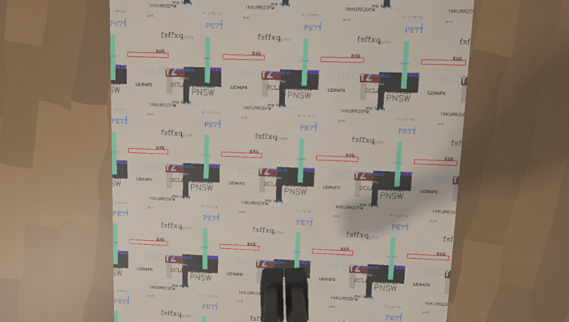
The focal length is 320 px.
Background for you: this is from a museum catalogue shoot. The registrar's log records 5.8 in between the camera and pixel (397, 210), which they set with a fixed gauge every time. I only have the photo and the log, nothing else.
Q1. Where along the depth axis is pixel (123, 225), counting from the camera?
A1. Depth: 6.1 in.

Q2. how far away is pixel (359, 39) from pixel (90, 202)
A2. It comes to 5.8 in.

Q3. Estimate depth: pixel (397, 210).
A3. It's 5.8 in.

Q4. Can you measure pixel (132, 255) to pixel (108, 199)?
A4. It comes to 1.2 in.

